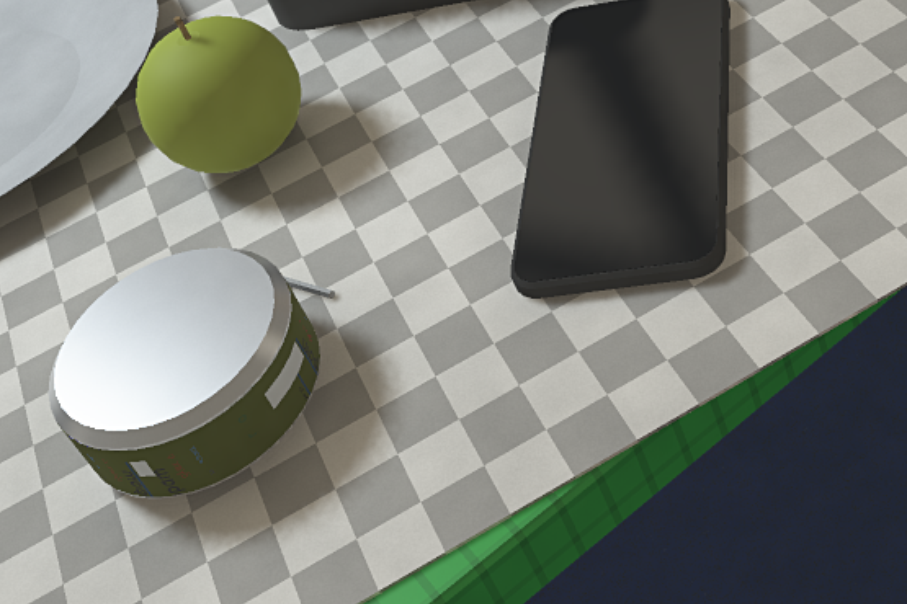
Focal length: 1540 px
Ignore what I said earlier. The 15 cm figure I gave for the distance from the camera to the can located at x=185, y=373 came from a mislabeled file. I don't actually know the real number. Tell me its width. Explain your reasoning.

Distance from the camera ≈ 49.8 cm
Edges: (76, 445), (296, 299)
Apparent size = sqrt((296 - 76)^2 + (445 - 299)^2) = 264 px
Actual size = distance from the camera * apparent size / focal length = 49.8 * 264 / 1540 = 8.5 cm
